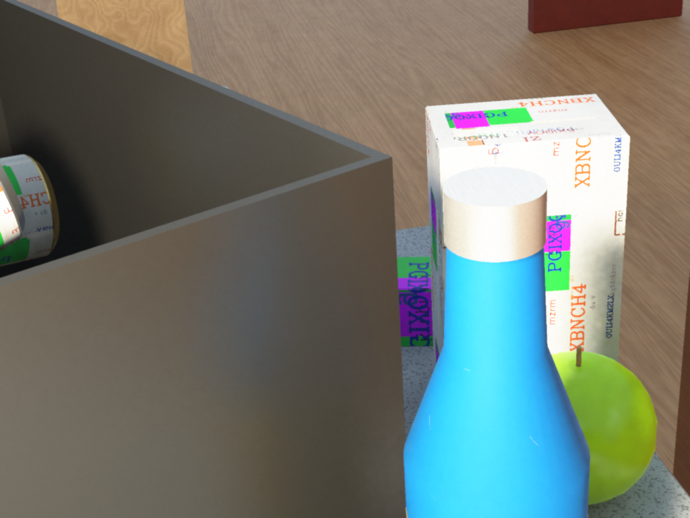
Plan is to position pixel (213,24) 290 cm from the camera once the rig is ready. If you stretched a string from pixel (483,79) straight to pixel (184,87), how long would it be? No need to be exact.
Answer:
approximately 285 cm
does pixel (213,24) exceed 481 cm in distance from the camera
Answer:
no
